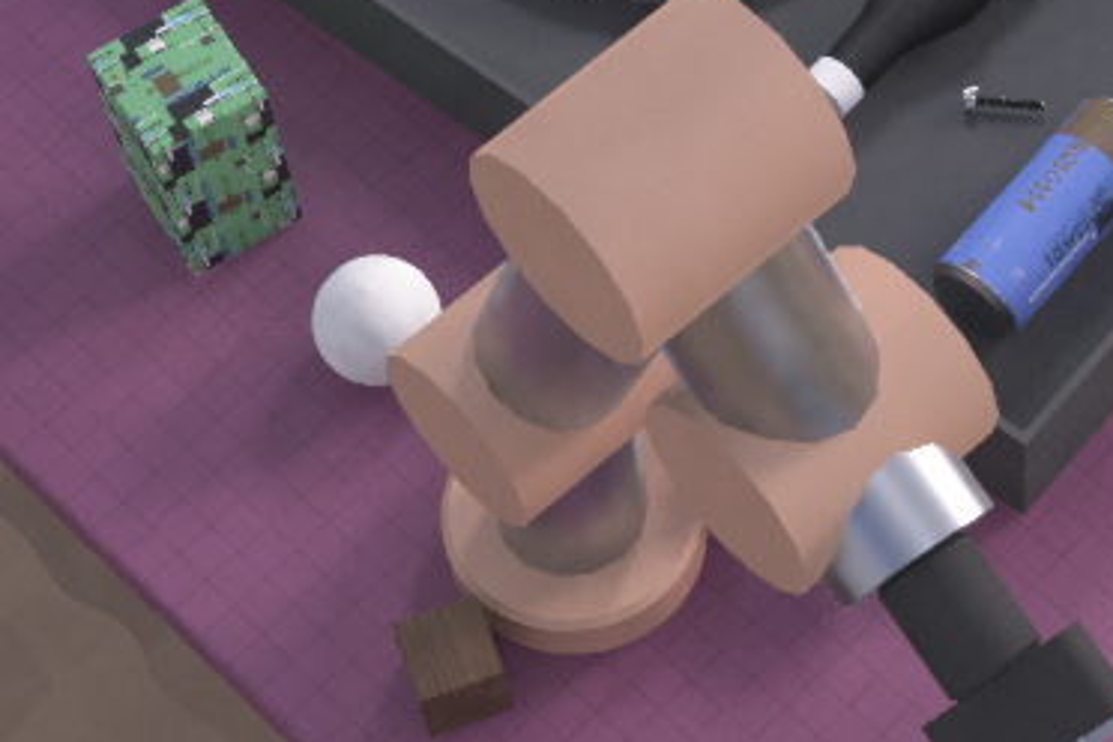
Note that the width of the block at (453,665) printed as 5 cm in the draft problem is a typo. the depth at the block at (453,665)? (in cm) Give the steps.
Physical span: about 4.2 cm
Opposite edges: (412, 680), (494, 651)
Span in the image = sqrt((494 - 412)^2 + (680 - 651)^2) = 87 px
Focal length: about 3700 px
Depth = focal length * physical span / span in the image = 3700 * 4.2 / 87 = 178.6 cm
